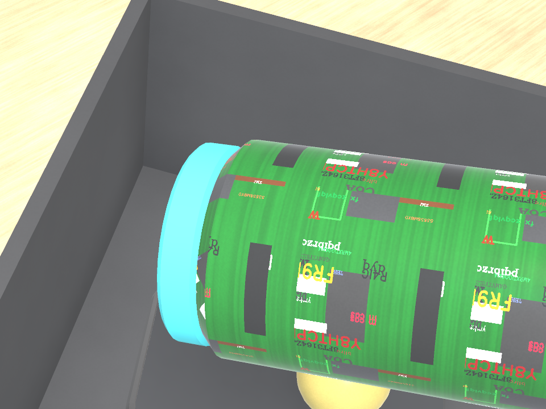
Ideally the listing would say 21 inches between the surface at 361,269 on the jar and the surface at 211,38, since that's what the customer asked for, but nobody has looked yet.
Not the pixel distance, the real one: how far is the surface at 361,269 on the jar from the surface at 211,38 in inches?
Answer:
6.4
